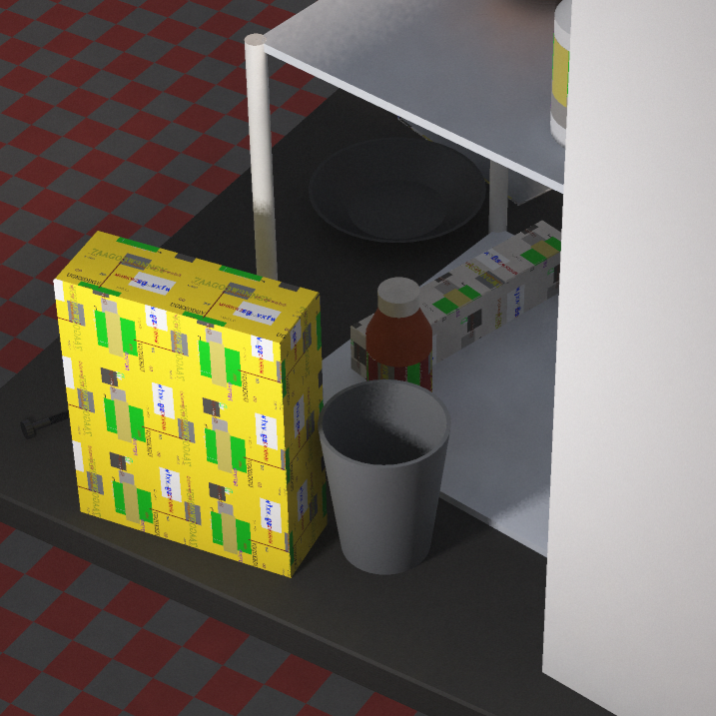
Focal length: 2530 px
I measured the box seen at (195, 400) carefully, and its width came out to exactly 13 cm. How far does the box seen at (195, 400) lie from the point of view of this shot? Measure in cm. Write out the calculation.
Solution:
Physical span = 13.0 cm (from the question)
Edge pixels: (64, 368), (319, 439)
Span in pixels = √((319 - 64)² + (439 - 368)²) = 265 px
Depth = focal length · physical span / span in pixels = 2530 · 13.0 / 265 = 124.1 cm
